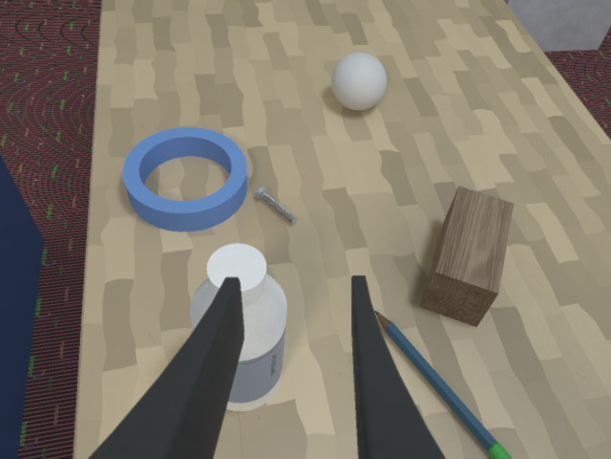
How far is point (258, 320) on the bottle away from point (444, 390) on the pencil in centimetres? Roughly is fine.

Approximately 16 centimetres.

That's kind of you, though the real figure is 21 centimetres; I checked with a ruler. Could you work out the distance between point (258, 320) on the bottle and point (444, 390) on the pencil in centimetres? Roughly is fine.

21 centimetres.

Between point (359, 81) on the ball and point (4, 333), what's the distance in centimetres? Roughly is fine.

Approximately 137 centimetres.

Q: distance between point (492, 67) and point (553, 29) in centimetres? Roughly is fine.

Approximately 258 centimetres.

